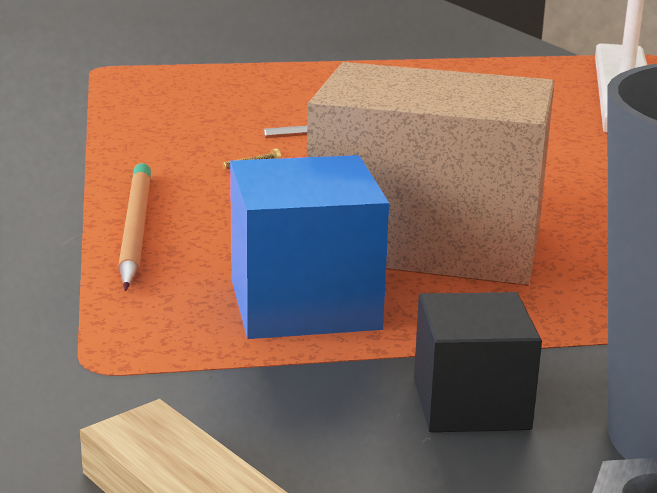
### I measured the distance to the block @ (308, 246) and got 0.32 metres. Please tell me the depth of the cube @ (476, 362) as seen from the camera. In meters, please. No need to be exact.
0.28

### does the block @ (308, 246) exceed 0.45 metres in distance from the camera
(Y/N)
N.

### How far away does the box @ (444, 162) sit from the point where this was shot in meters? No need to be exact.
0.35

